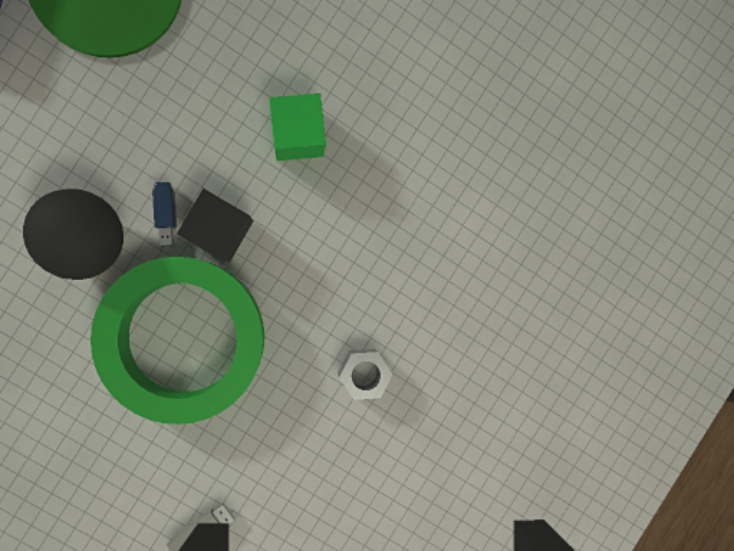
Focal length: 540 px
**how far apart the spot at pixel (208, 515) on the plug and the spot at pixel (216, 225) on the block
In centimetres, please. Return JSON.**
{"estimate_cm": 19.8}

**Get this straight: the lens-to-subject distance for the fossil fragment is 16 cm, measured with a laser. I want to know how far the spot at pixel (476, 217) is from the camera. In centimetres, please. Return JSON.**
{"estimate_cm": 39.5}

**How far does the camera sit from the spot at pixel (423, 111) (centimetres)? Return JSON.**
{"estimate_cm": 39.1}

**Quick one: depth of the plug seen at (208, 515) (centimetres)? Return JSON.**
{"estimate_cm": 35.6}

